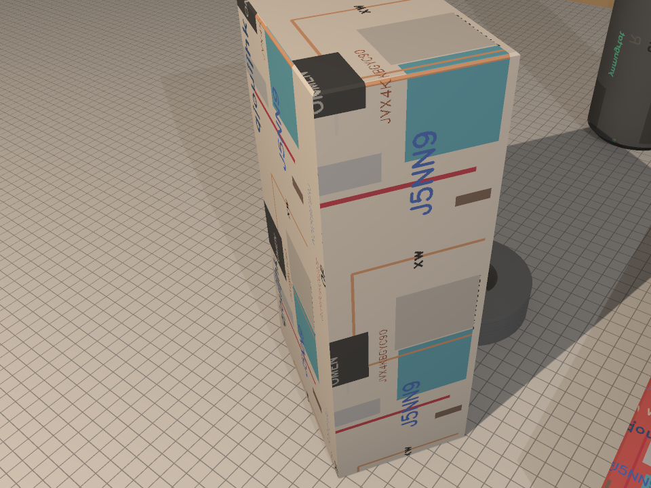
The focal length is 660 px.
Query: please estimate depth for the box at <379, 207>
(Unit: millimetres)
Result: 198 mm
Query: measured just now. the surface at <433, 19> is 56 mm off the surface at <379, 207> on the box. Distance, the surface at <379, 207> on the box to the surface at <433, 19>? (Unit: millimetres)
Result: 56 mm
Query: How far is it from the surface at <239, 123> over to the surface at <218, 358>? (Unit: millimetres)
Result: 229 mm
